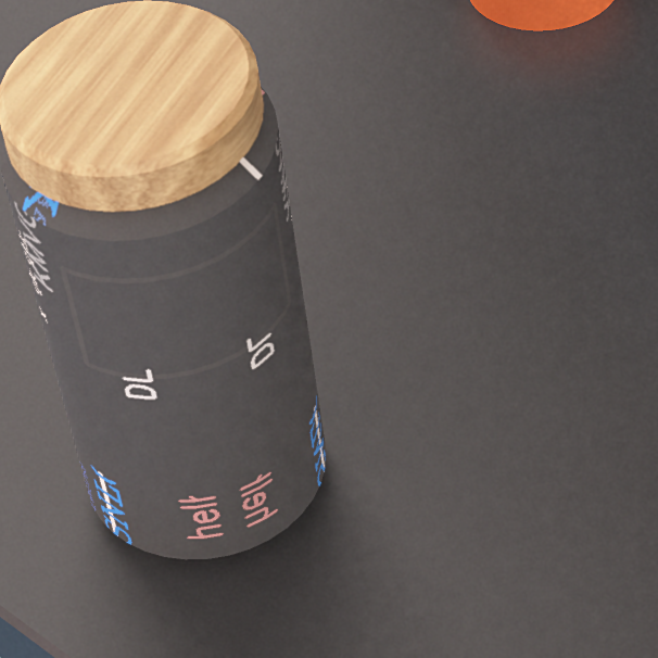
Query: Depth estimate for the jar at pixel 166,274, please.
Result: 52.5 cm
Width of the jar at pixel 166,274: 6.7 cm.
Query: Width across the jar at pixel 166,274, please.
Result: 6.7 cm
